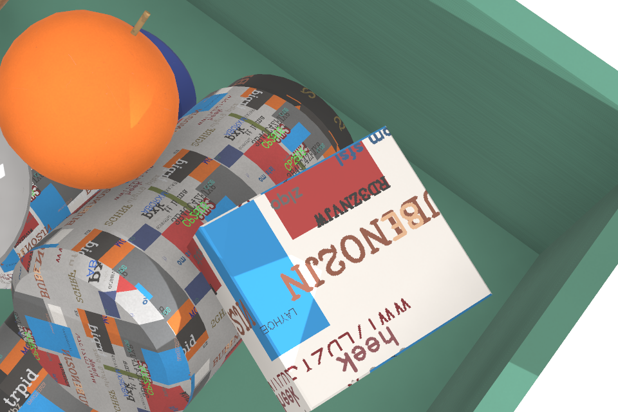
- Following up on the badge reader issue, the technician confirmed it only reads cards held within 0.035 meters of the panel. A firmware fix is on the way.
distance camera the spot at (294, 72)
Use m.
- 0.617 meters
